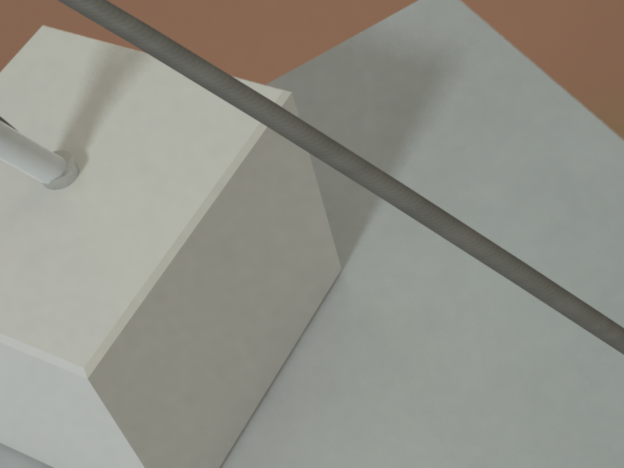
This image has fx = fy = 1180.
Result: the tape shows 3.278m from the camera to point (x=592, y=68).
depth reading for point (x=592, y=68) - 3.278m.
